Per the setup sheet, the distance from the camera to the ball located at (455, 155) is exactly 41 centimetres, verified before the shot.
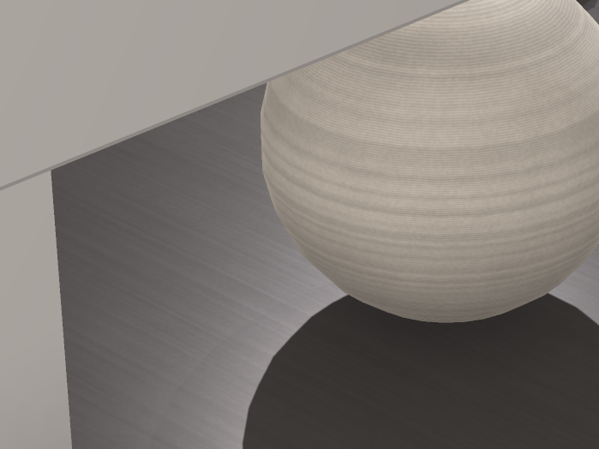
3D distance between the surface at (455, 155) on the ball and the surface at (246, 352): 5 centimetres
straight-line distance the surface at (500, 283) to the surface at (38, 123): 20.3 centimetres
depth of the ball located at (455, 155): 41 centimetres
